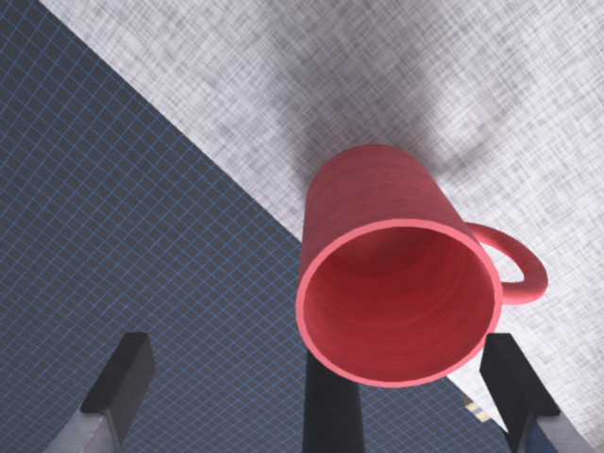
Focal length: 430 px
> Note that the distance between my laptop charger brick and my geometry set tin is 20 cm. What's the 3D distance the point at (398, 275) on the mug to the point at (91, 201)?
~126.7 cm
